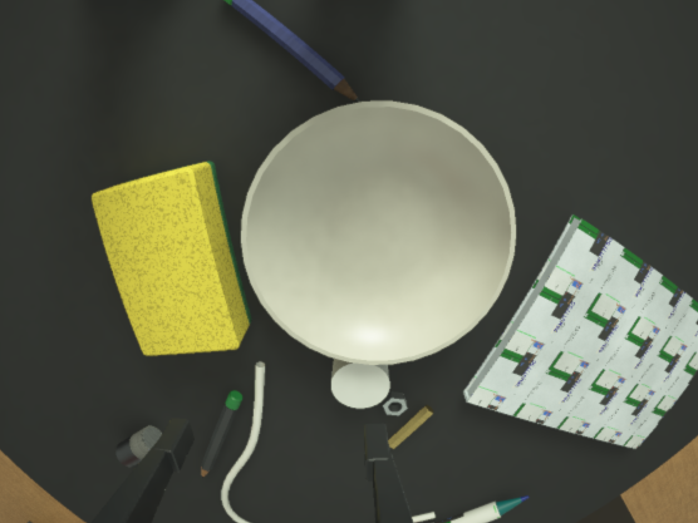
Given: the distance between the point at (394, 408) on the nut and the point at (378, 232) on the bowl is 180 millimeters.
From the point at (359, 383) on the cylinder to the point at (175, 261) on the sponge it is 183 millimeters.
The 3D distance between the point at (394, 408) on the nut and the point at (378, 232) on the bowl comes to 180 millimeters.
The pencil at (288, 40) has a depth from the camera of 255 millimeters.
